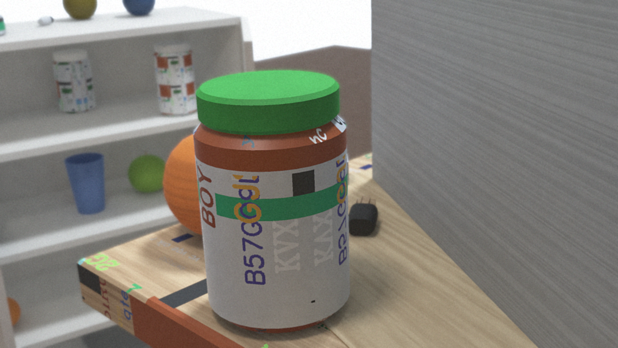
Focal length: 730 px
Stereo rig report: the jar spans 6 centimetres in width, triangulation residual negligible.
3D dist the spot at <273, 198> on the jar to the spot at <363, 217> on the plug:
11.8 centimetres
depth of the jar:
27.5 centimetres
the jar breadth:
6 centimetres
